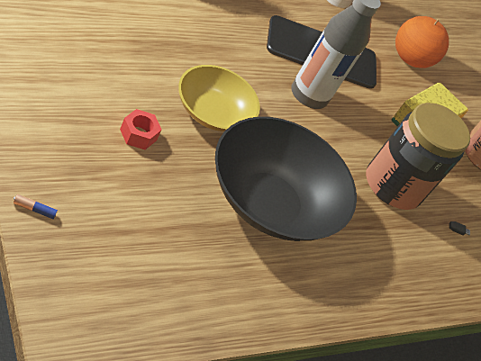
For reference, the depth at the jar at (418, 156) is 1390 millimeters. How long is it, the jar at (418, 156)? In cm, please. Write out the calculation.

Distance from the camera = 139.0 cm (as stated)
Edge pixels: (381, 198), (454, 113)
Size in the image = √((454 - 381)² + (198 - 113)²) = 112 px
Focal length ≈ 860 px
True size = distance from the camera · size in the image / focal length = 139.0 · 112 / 860 = 18.1 cm
